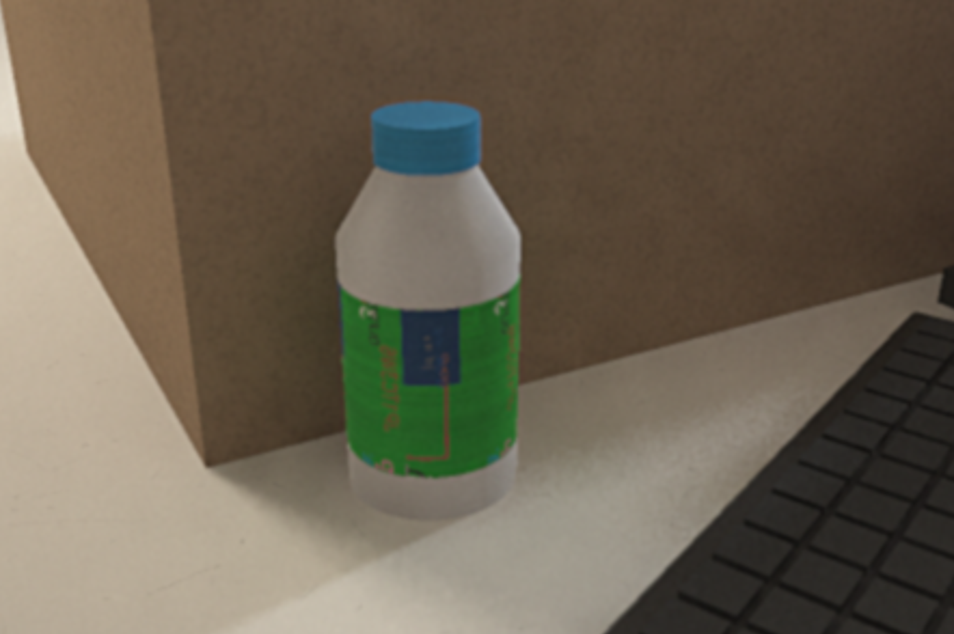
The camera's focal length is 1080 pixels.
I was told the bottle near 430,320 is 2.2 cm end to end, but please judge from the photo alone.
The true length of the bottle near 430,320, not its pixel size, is 12.2 cm.
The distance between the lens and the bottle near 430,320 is 29.7 cm.
